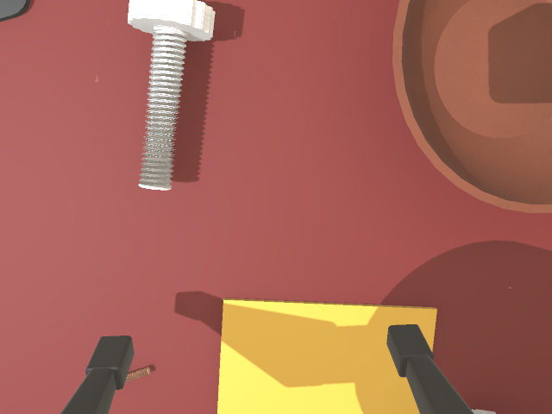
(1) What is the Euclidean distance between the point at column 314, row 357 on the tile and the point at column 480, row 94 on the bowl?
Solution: approximately 125 mm
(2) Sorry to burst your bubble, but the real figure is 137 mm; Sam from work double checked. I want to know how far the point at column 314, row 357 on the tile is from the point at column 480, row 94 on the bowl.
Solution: 137 mm
